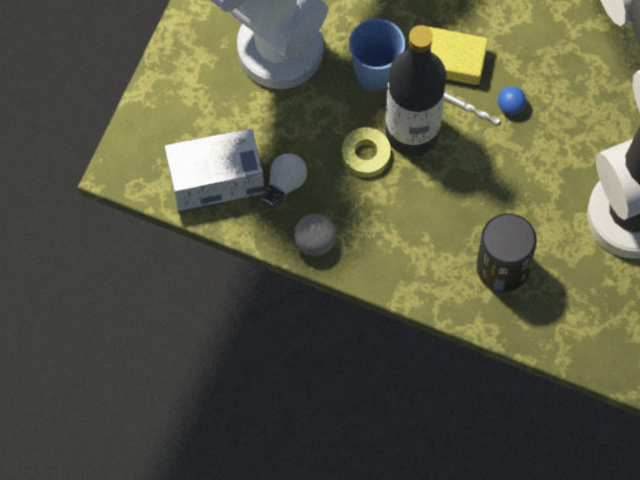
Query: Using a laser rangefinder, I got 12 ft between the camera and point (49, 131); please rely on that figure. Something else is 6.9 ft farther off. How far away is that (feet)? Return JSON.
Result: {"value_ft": 18.9}
